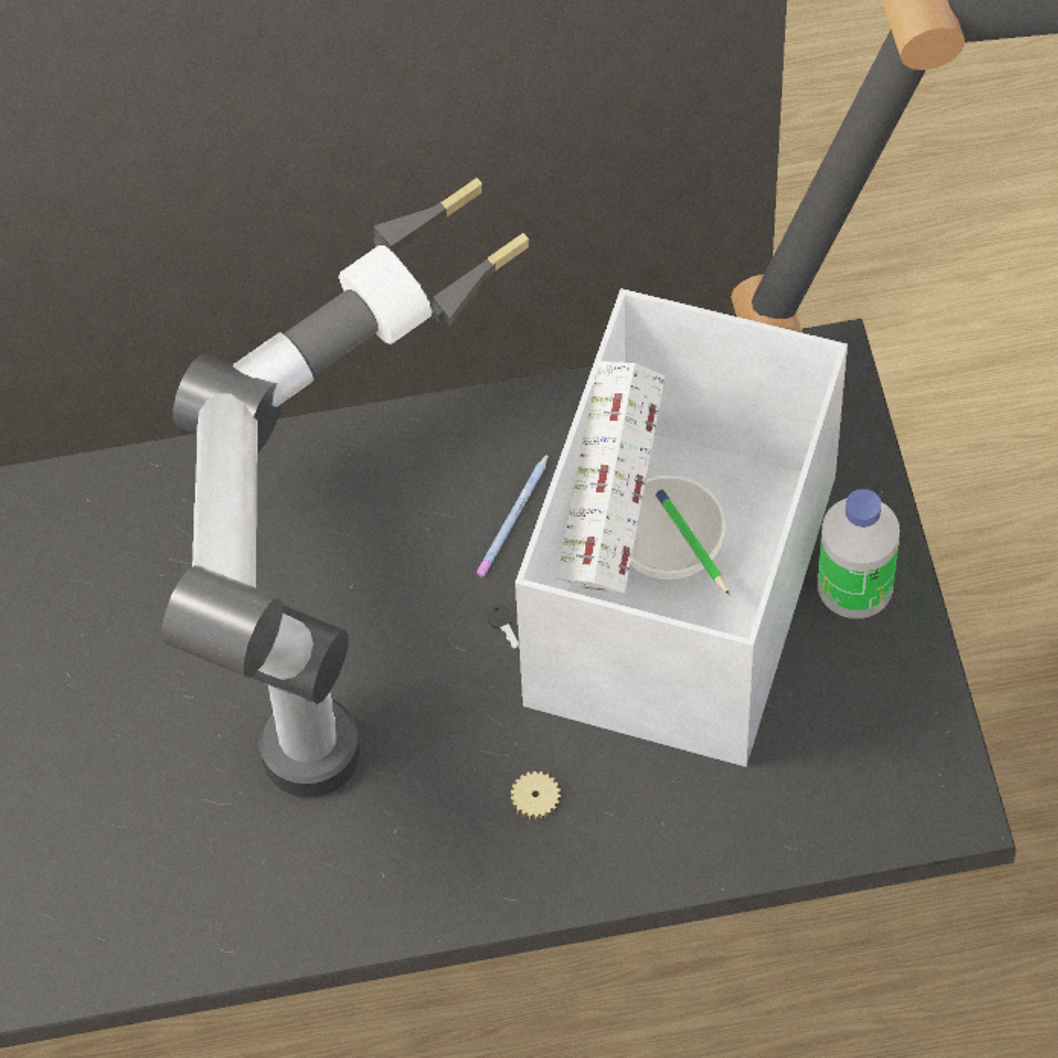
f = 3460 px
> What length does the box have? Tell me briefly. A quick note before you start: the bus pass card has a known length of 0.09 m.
Approximately 0.19 m.
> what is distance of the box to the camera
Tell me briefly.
2.88 m, roughly.
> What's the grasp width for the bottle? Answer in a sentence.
My estimate is 0.06 m.
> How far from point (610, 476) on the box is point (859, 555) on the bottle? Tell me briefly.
Around 0.23 m.
